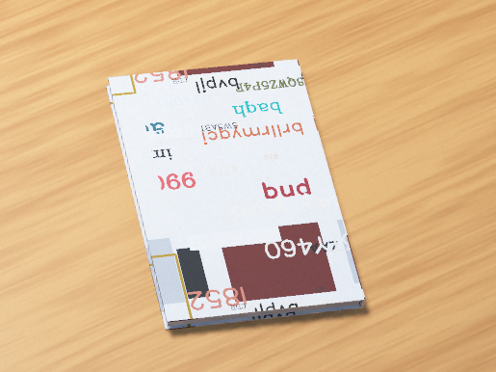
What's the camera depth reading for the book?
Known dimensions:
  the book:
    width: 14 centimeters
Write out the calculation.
Physical size: about 14.0 cm (as stated)
Edges: (138, 216), (328, 170)
Apparent size = sqrt((328 - 138)^2 + (216 - 170)^2) = 195 px
Focal length: about 3150 px
Depth = focal length * physical size / apparent size = 3150 * 14.0 / 195 = 226.2 cm
